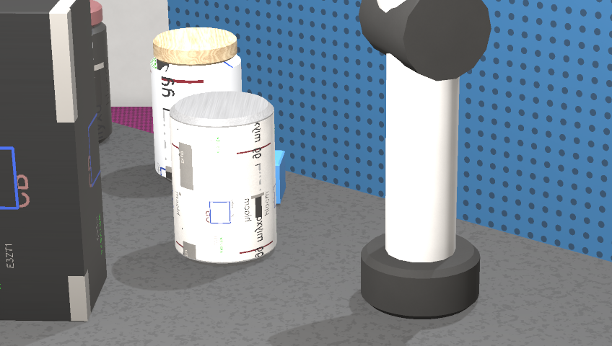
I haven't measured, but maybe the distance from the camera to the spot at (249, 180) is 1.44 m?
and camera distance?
1.06 m.
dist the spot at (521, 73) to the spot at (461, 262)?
They're about 0.41 m apart.
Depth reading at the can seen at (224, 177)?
1.06 m.
